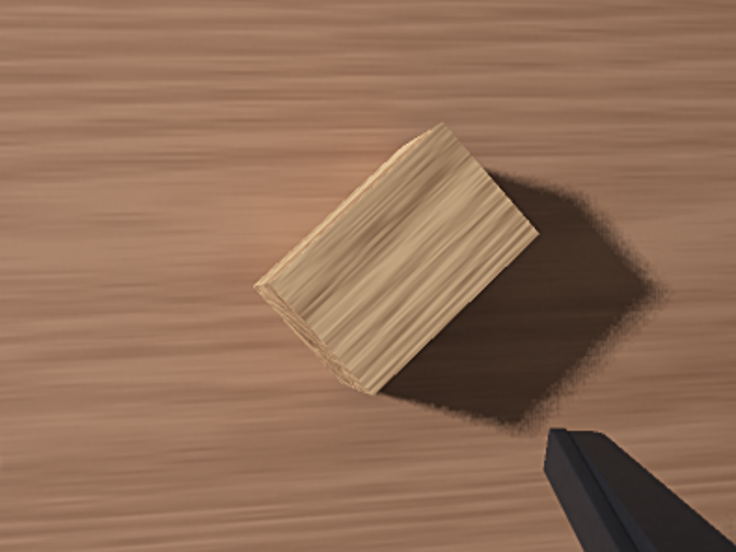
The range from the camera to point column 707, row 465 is 0.25 meters.
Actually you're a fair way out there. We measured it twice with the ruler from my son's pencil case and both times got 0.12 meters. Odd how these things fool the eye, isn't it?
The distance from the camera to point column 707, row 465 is 0.12 meters.
